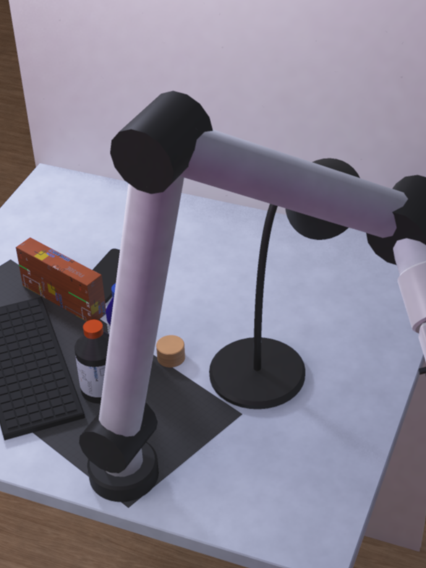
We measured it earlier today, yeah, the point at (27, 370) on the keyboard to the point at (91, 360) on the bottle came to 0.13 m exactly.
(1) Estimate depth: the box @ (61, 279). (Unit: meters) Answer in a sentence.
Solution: In camera coordinates, the box @ (61, 279) has a depth of 1.55 m.
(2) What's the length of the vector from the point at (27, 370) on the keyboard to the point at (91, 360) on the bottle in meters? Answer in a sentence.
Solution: Measured point to point, the point at (27, 370) on the keyboard and the point at (91, 360) on the bottle are 0.13 m apart.
